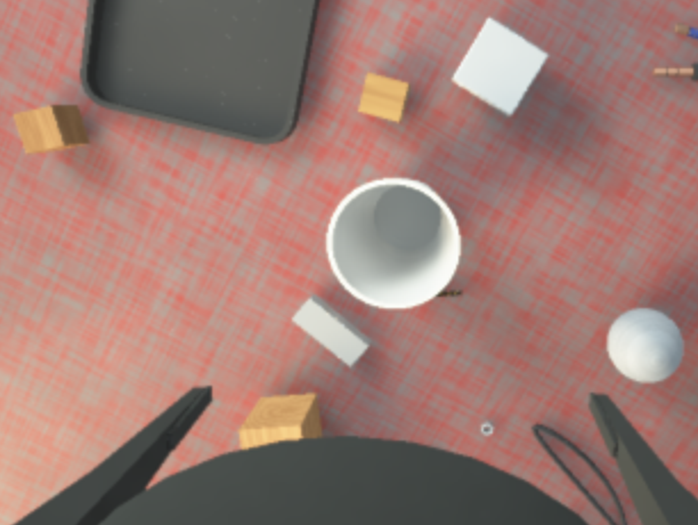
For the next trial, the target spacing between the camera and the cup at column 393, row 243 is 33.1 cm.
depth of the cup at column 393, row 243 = 46.2 cm
